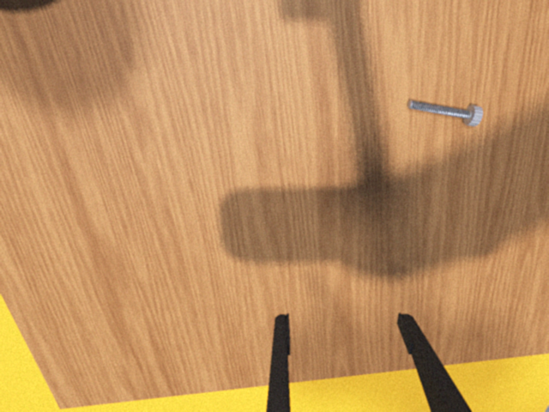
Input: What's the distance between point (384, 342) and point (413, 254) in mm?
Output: around 67 mm
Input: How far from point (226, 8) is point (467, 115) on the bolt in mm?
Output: around 121 mm
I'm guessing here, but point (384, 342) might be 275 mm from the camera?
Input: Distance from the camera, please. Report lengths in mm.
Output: around 265 mm
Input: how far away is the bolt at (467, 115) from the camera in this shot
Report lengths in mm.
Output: around 195 mm
